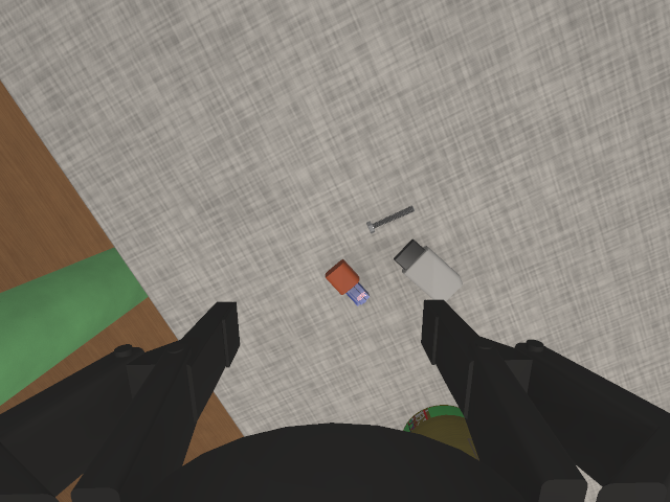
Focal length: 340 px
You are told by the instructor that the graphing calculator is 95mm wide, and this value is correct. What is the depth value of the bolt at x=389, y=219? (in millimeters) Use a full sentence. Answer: The depth of the bolt at x=389, y=219 is 237mm.
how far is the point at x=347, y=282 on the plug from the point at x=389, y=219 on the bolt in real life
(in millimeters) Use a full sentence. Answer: The Euclidean distance from the point at x=389, y=219 on the bolt to the point at x=347, y=282 on the plug measures 54mm.
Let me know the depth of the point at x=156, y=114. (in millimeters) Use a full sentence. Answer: Seen from the camera, the point at x=156, y=114 lies at a depth of 225mm.
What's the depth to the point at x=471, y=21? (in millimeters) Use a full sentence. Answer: The depth at the point at x=471, y=21 is 210mm.
